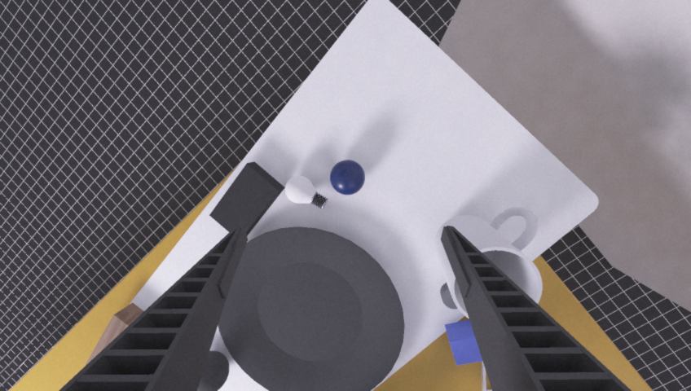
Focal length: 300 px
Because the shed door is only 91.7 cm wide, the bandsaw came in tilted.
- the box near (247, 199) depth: 38.6 cm
